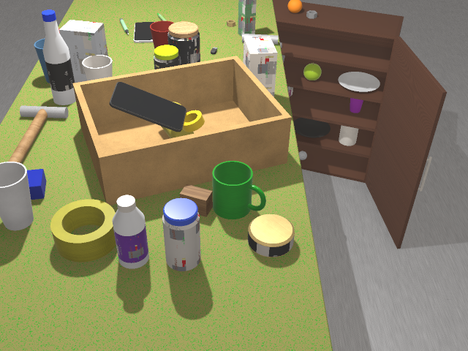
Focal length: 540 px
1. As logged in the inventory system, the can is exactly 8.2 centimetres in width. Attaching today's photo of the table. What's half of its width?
That would be 4.1 centimetres.
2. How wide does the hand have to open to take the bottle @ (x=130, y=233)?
5.4 centimetres wide.
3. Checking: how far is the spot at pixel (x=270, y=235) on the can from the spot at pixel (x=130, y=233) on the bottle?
25.1 centimetres
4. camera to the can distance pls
That's 98.5 centimetres.
